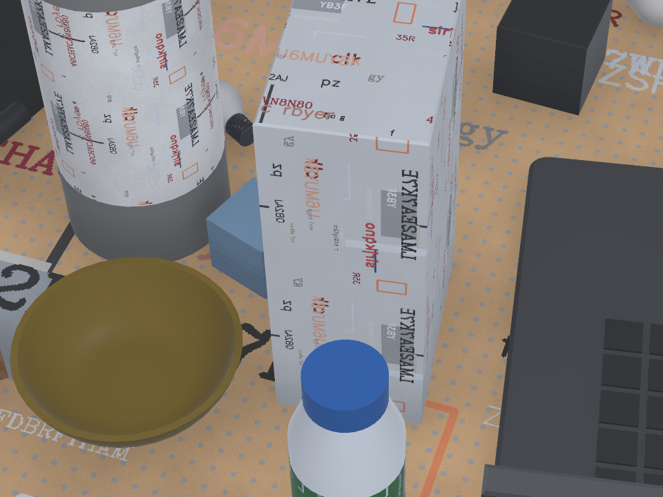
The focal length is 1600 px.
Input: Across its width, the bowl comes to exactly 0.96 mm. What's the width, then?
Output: I think there's been a mix-up: it looks like 95 mm, not 0.96 mm.
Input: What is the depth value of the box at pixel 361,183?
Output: approximately 562 mm
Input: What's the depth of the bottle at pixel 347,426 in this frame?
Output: approximately 541 mm
